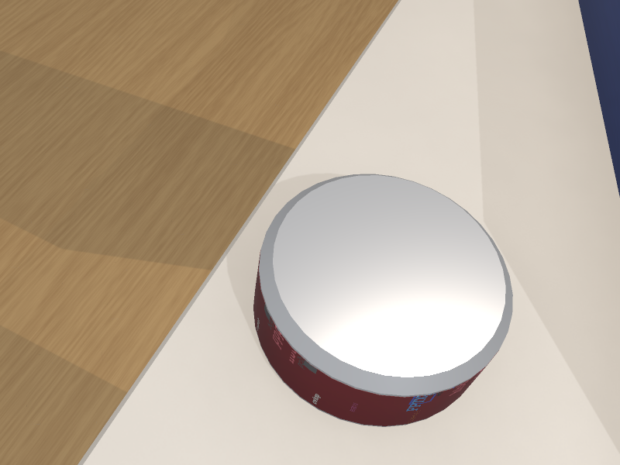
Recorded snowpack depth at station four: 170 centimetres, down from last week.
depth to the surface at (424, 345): 20 centimetres
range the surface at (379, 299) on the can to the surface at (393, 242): 2 centimetres
